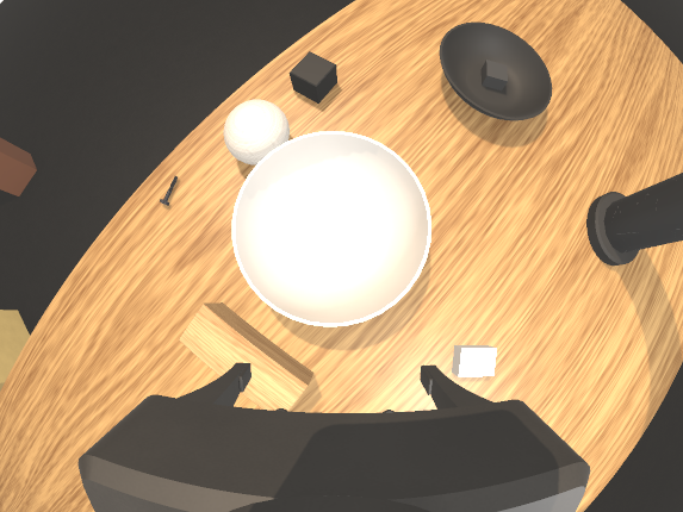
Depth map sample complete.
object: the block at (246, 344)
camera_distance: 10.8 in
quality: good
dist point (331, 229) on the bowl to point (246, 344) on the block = 5.4 in
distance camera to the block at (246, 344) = 10.8 in
